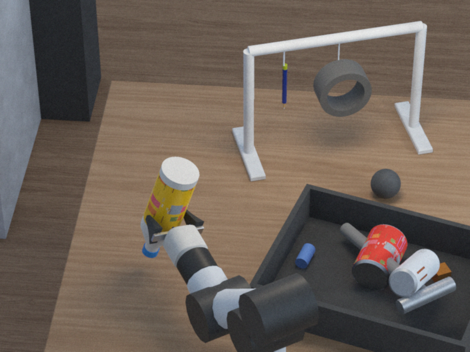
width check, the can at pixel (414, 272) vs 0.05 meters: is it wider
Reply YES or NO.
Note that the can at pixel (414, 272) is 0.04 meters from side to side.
NO
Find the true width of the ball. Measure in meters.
0.04 meters wide.
